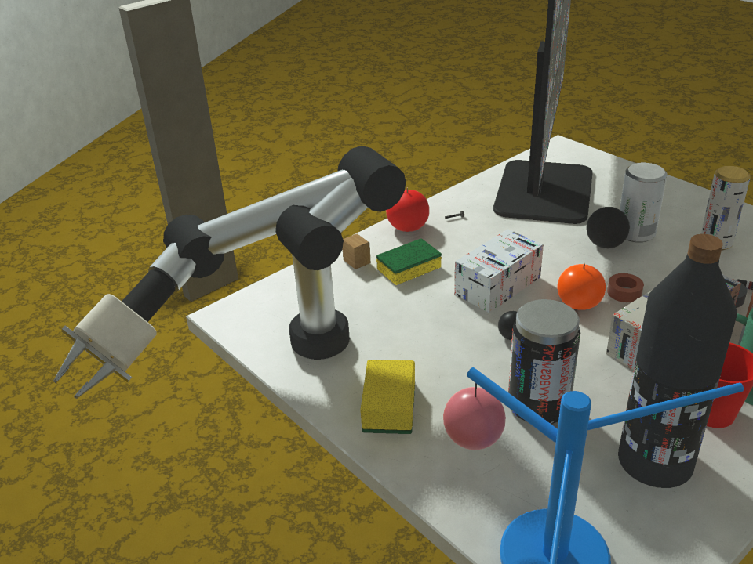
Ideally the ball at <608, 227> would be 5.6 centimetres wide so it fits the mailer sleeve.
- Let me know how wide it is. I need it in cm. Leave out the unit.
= 6.9
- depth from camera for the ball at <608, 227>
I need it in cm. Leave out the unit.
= 129.2
